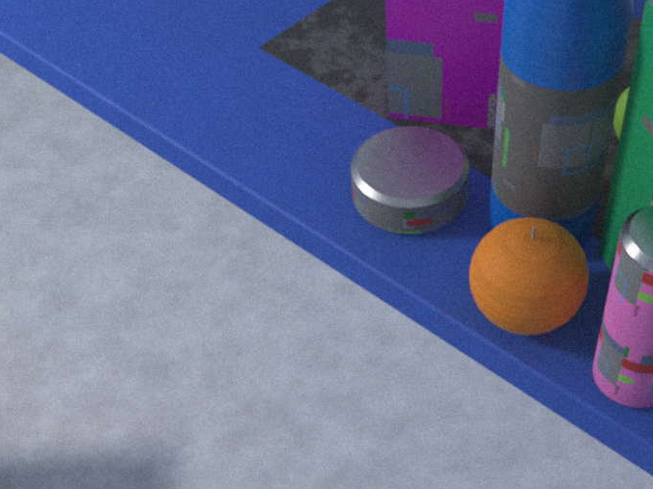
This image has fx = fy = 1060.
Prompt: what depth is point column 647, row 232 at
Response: approx. 0.563 meters

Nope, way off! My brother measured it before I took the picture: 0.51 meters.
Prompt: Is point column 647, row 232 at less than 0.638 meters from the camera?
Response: yes

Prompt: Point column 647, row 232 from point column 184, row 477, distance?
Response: approx. 1.126 meters

